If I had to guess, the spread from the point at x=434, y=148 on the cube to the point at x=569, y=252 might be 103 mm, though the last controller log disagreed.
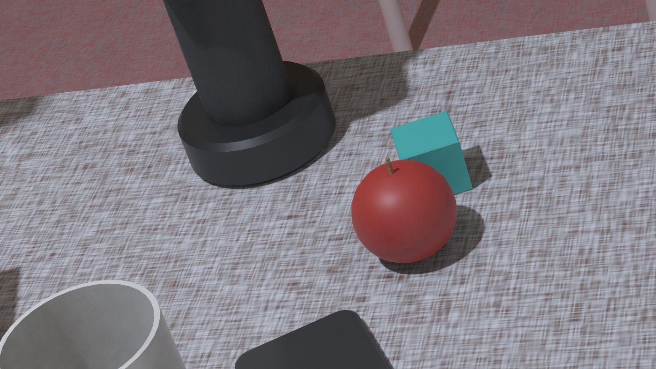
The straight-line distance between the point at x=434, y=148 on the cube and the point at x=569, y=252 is 108 mm.
